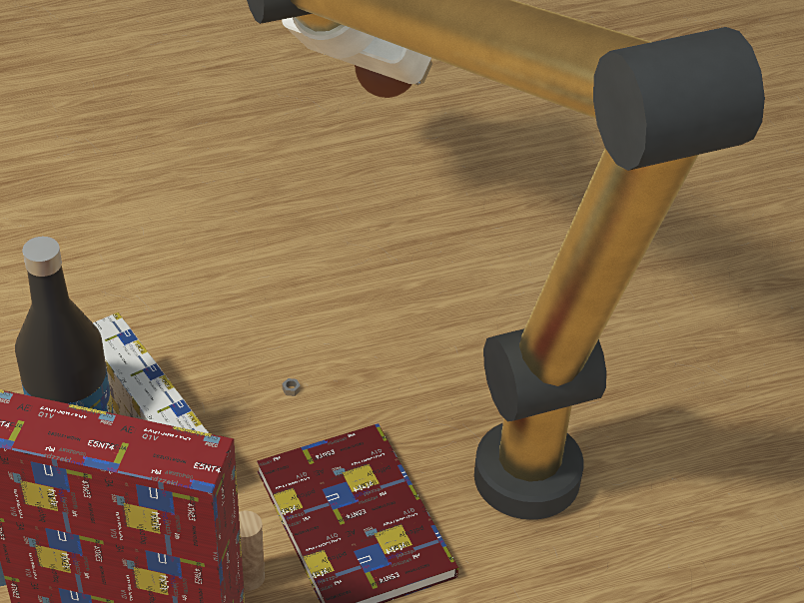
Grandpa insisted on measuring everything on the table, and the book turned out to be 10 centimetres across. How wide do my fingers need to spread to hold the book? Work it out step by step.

Real size = 10.0 cm (as stated)
So the width is 10.0 cm.
